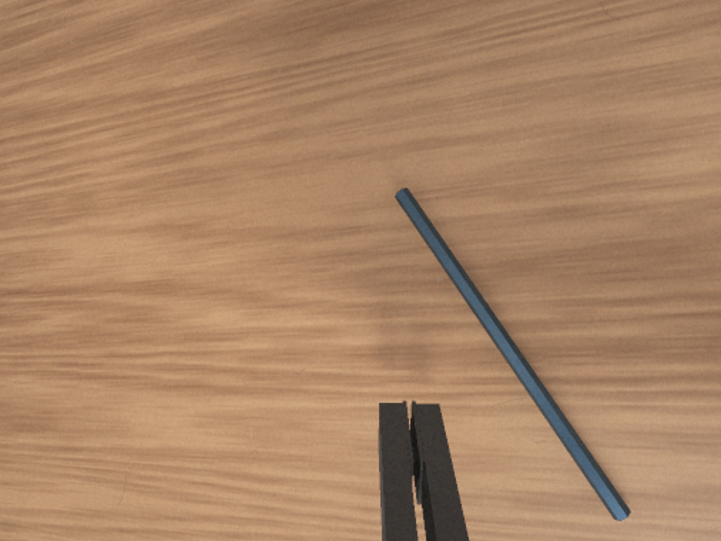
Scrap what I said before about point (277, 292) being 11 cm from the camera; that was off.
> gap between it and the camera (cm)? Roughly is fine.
The depth is 14 cm.
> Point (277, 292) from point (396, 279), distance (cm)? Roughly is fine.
It comes to 3 cm.
